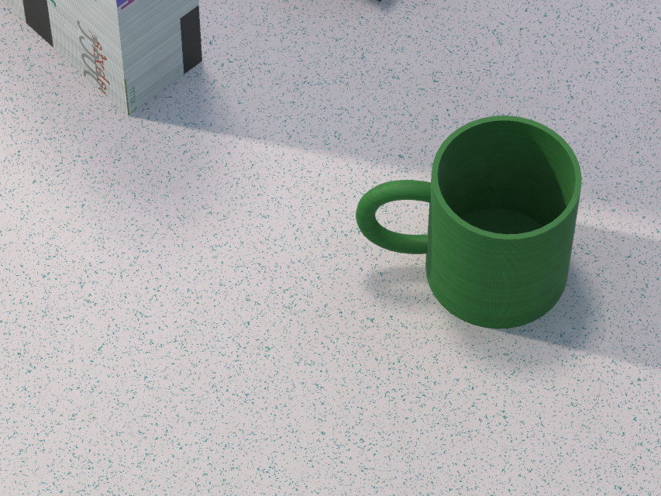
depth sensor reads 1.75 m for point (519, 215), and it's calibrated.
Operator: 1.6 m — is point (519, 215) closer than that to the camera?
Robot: nope
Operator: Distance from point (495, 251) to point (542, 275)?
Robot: 0.05 m
